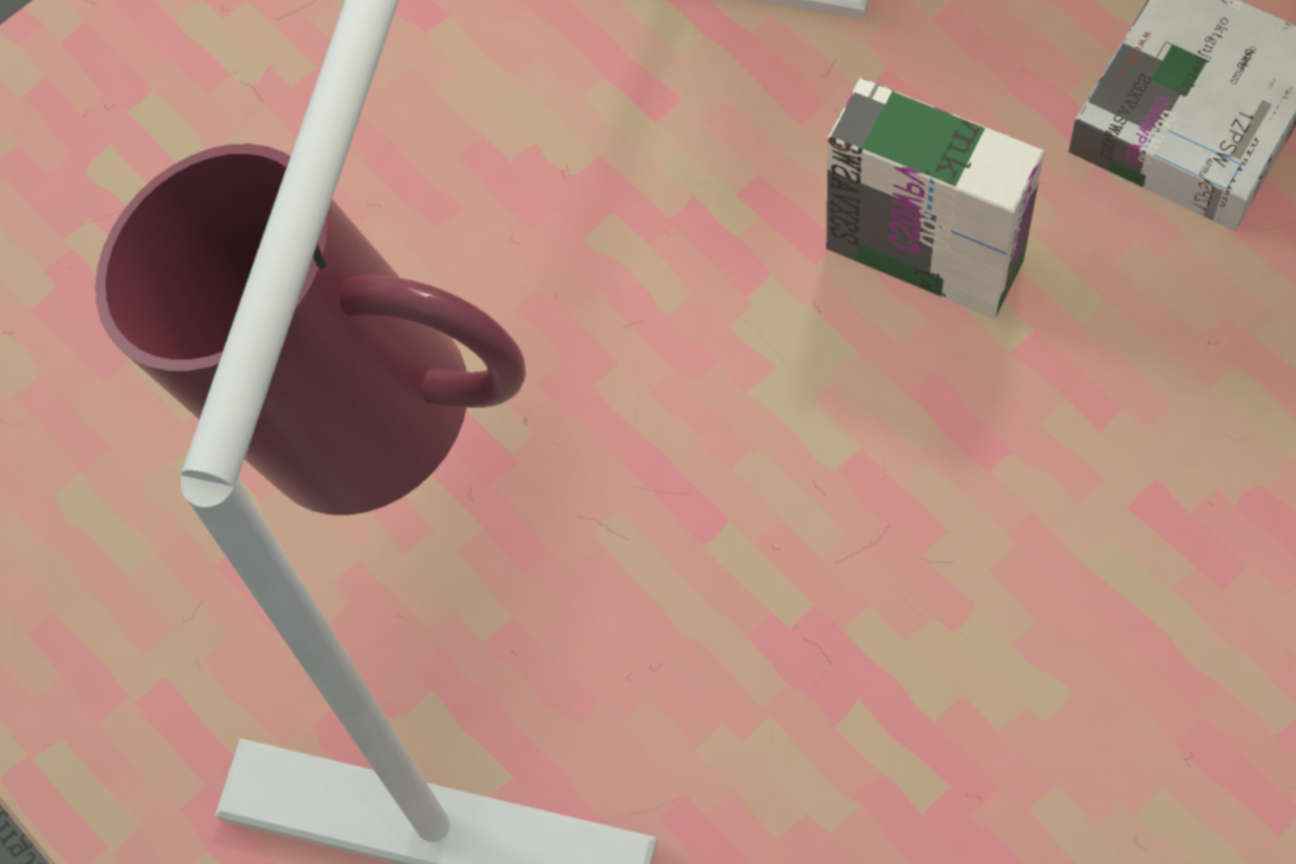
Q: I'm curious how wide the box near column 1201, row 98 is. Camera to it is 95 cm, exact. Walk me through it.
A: Distance ≈ 95.0 cm (given)
Edges: (1114, 56), (1287, 138)
Span in pixels = √((1287 − 1114)² + (138 − 56)²) = 191 px
Focal length ≈ 2330 px
Real span = distance × span in pixels ÷ focal length = 95.0 × 191 ÷ 2330 = 7.8 cm
